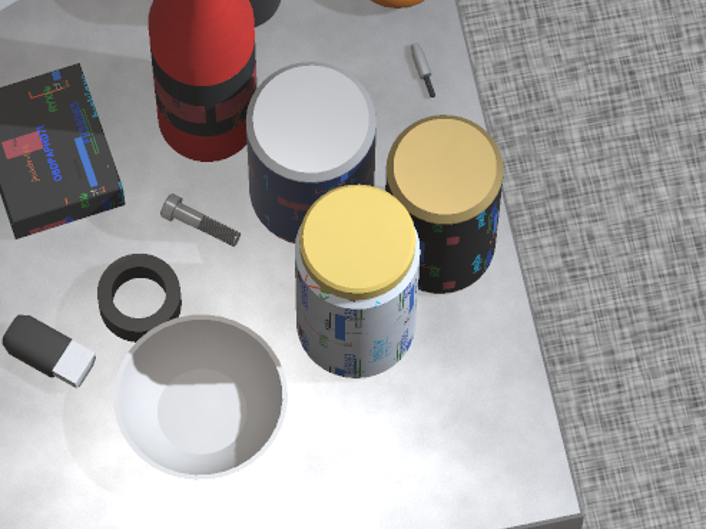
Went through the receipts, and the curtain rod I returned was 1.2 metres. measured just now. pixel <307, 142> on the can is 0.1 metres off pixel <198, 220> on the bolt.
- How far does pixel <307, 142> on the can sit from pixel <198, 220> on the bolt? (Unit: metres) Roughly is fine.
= 0.1
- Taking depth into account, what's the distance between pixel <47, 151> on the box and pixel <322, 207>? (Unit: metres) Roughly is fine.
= 0.2
